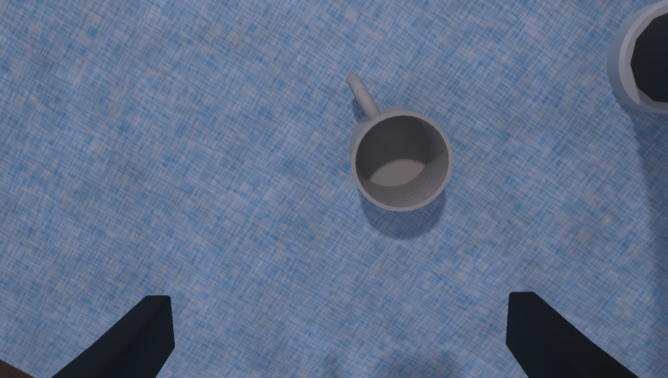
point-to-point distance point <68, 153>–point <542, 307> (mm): 420
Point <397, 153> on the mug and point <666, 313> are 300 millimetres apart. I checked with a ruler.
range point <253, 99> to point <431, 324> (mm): 266
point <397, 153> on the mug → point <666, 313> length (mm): 300
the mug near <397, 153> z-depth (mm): 409
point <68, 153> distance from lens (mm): 417
